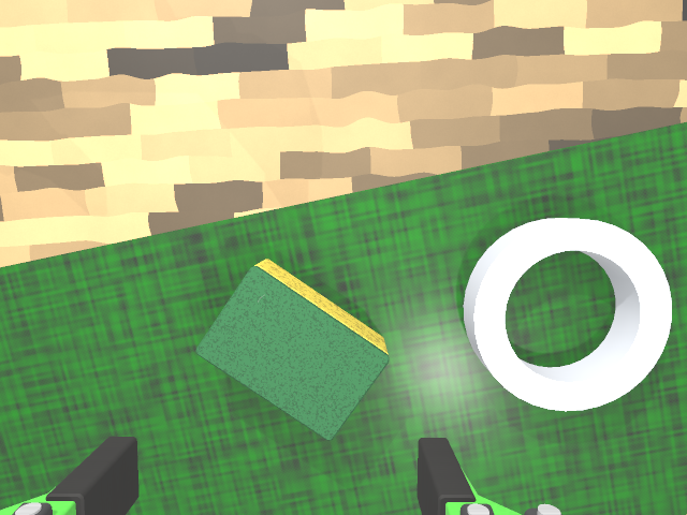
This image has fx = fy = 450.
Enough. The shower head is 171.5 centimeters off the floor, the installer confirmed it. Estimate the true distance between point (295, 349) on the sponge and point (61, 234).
approximately 16.5 centimeters
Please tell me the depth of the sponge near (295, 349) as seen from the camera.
approximately 24.3 centimeters
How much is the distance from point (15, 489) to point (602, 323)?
approximately 39.3 centimeters
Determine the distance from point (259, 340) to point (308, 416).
approximately 5 centimeters
